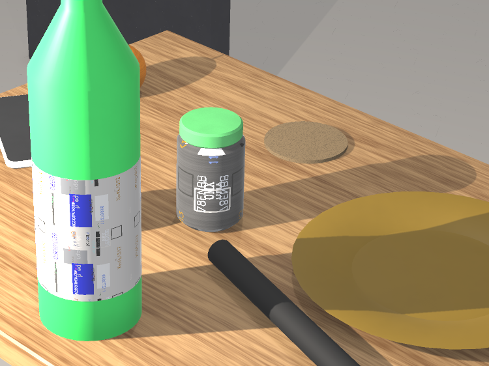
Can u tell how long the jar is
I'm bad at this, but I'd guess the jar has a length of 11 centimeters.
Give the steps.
Distance ≈ 133.6 cm
Edge pixels: (210, 231), (211, 107)
Size in pixels = √((211 − 210)² + (231 − 107)²) = 124 px
Focal length ≈ 1420 px
Actual size = distance × size in pixels ÷ focal length = 133.6 × 124 ÷ 1420 = 11.7 cm
